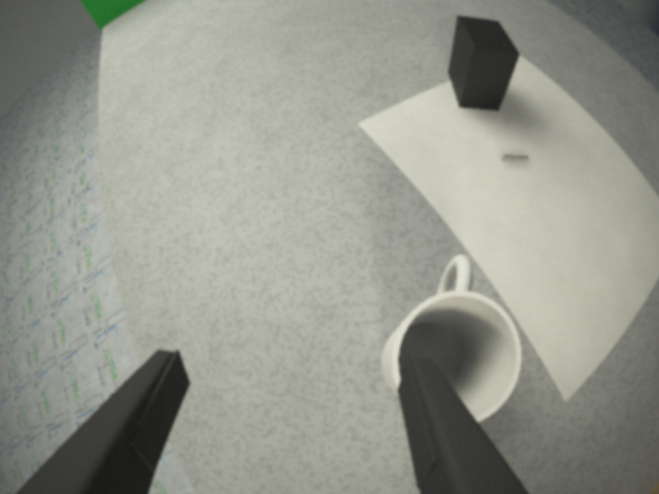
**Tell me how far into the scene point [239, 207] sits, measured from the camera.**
0.327 metres

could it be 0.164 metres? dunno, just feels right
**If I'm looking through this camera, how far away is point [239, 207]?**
0.327 metres

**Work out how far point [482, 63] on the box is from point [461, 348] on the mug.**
0.29 metres

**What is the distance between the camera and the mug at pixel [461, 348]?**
0.244 metres

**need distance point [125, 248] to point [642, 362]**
0.616 metres

